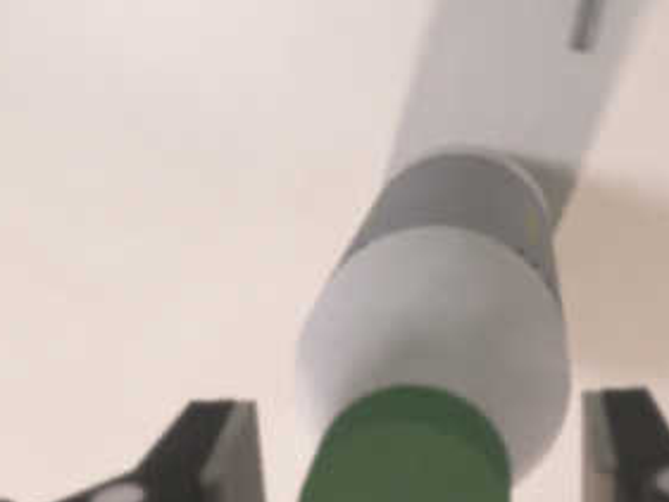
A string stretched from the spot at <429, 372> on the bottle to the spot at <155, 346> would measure 175 millimetres.
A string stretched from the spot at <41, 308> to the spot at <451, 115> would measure 135 millimetres.
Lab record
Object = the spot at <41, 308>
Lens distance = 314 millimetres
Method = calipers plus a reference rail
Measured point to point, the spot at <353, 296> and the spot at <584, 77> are 126 millimetres apart.
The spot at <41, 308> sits 314 millimetres from the camera.
